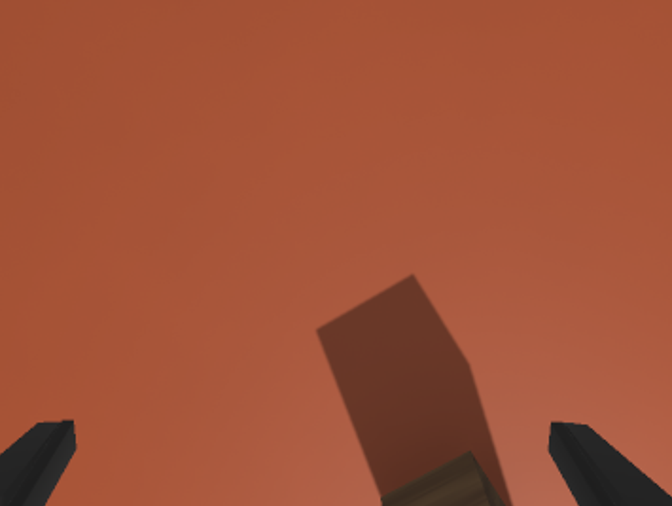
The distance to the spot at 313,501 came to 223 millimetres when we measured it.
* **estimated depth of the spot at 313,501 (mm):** 223
